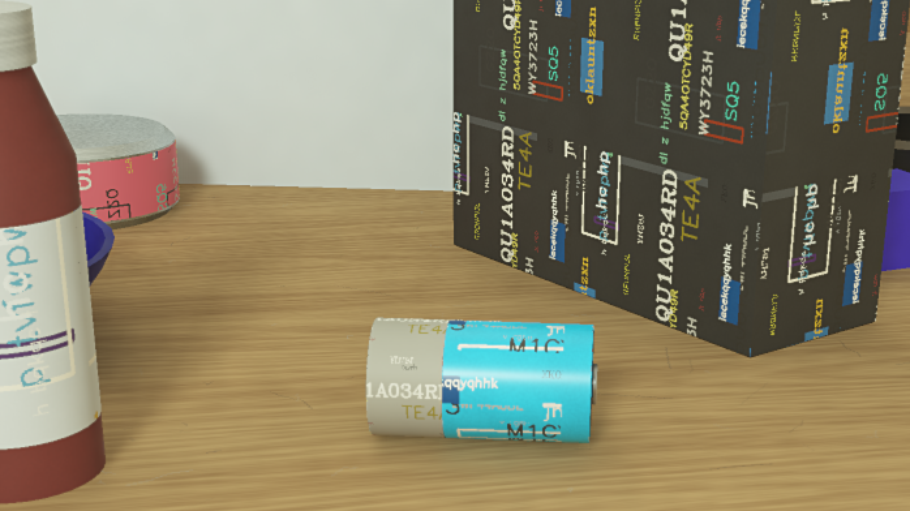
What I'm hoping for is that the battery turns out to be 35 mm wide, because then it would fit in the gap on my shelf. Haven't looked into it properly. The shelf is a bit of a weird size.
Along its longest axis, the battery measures 62 mm.
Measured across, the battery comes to 32 mm.
